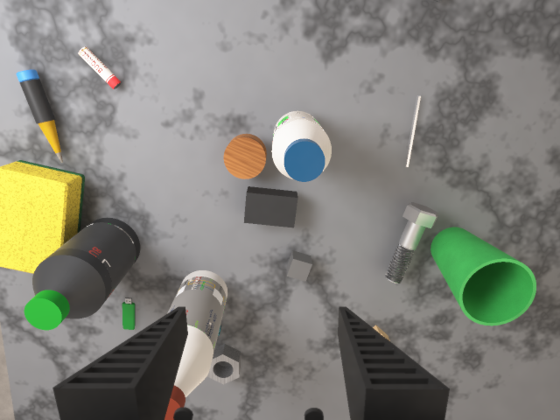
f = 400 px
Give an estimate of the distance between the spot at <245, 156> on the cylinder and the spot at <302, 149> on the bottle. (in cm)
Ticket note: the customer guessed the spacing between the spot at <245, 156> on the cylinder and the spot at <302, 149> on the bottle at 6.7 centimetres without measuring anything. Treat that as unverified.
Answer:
12.1
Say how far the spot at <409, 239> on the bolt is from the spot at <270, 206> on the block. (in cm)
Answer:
15.2
